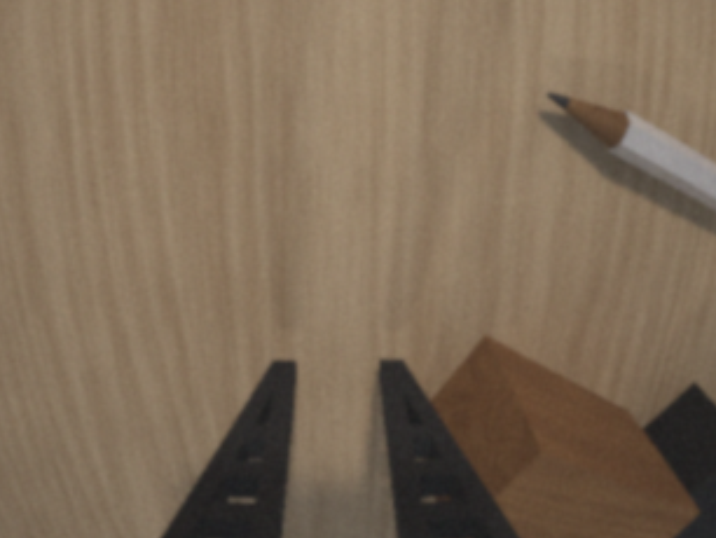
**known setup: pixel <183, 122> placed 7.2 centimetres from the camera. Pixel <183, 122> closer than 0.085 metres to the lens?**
yes

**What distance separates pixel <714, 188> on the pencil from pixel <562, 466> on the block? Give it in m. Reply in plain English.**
Measured point to point, pixel <714, 188> on the pencil and pixel <562, 466> on the block are 0.048 metres apart.

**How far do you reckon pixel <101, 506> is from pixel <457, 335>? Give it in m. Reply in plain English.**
Pixel <101, 506> and pixel <457, 335> are 0.081 metres apart.

